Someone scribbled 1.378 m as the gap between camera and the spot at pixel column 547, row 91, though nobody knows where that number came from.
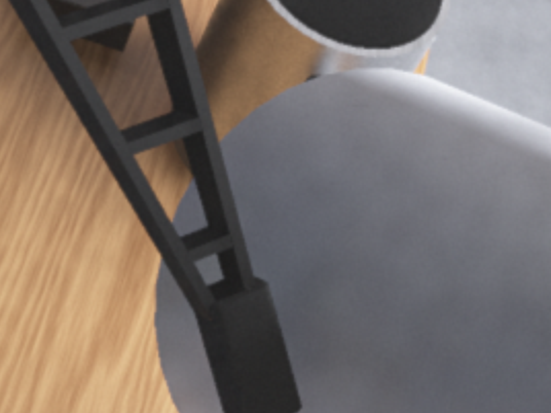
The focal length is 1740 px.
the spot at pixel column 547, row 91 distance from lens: 1.778 m
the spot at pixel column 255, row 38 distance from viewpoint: 0.602 m
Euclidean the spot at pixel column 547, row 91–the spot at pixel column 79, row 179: 1.183 m
